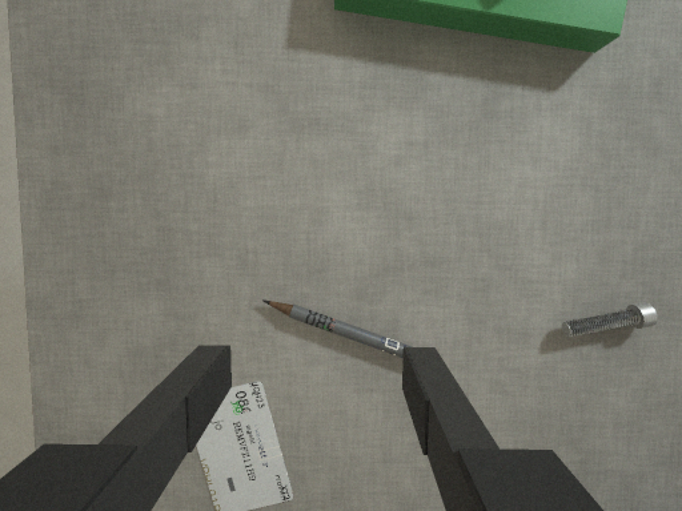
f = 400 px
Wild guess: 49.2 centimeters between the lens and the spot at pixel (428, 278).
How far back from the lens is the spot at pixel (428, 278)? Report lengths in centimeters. About 25.7 centimetres.
